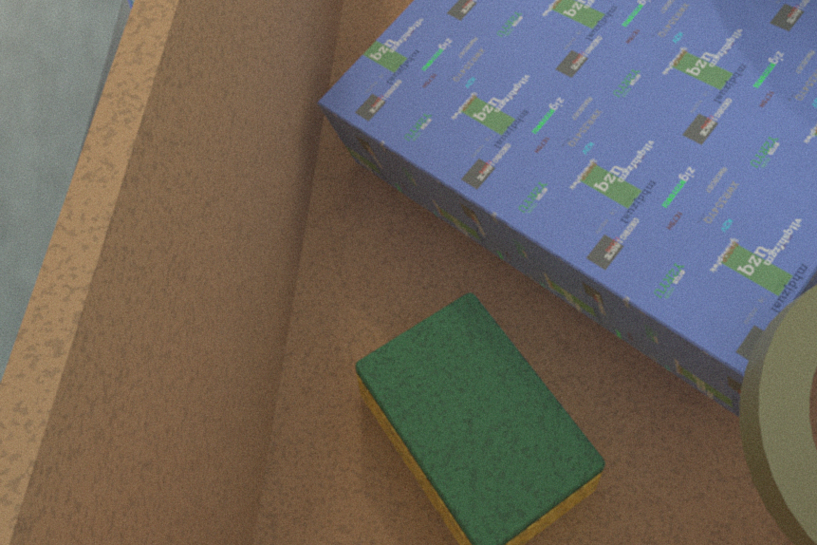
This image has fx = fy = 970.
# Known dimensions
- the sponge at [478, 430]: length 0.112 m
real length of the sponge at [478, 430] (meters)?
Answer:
0.112 m
